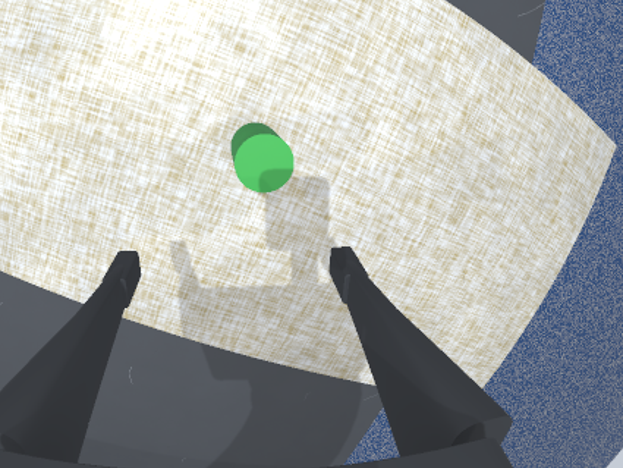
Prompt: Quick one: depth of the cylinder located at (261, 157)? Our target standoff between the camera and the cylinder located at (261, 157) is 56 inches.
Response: 7.6 inches.

